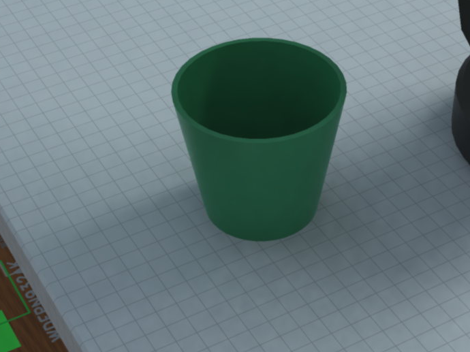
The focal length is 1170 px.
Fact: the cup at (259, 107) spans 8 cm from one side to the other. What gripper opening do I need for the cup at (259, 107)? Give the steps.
Physical size = 8.0 cm, as given
There's nothing to calculate: the width is 8.0 cm.
